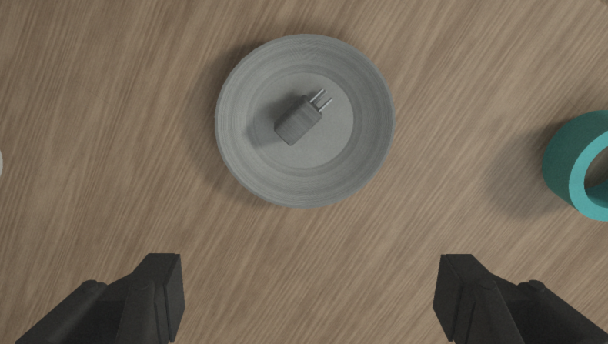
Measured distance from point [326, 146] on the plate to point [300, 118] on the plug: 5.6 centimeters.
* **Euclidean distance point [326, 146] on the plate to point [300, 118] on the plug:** 5.6 centimeters.
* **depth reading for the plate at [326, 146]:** 44.8 centimeters.
